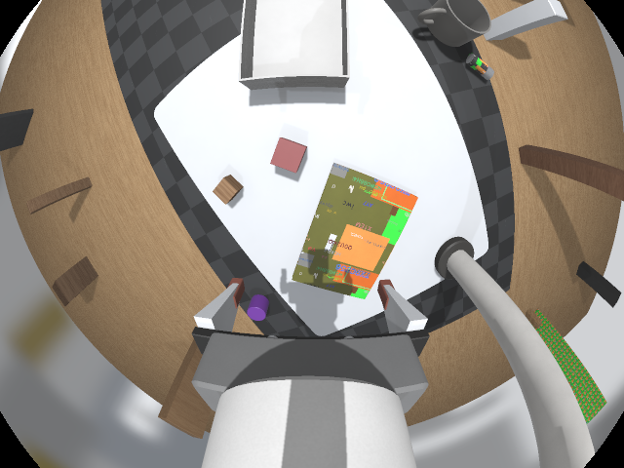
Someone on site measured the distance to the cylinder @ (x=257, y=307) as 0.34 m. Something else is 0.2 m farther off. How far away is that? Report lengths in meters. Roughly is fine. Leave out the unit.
0.54
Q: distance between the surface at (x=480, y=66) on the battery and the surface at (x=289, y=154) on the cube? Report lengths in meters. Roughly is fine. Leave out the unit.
0.31
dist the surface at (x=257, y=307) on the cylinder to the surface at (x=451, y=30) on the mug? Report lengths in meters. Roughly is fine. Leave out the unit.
0.5
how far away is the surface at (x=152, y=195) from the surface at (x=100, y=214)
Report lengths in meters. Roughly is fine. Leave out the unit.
0.56
